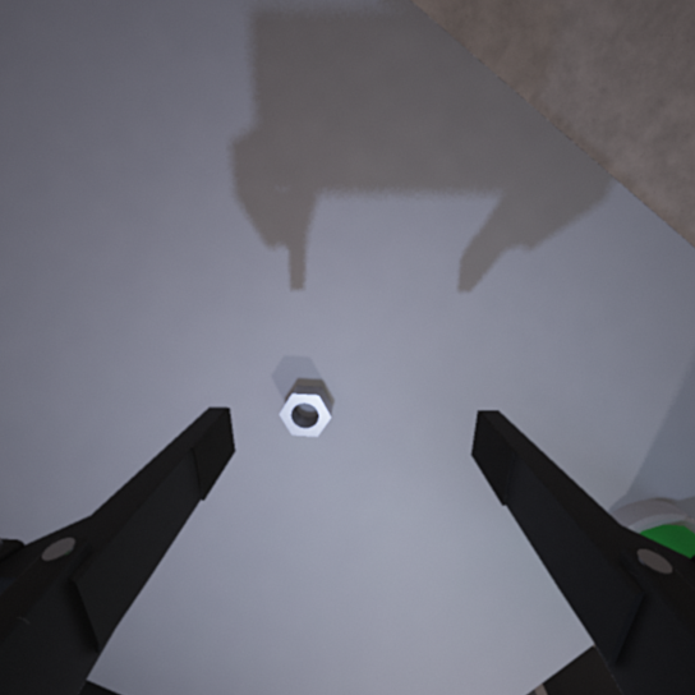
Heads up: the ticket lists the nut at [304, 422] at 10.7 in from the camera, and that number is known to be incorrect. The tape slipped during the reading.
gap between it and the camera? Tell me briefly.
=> The distance from the camera to the nut at [304, 422] is 10.1 in.
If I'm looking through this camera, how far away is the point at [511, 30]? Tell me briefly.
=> The z-distance from the camera to the point at [511, 30] is 27.5 in.
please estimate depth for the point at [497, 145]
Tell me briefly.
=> Seen from the camera, the point at [497, 145] lies at a depth of 8.2 in.
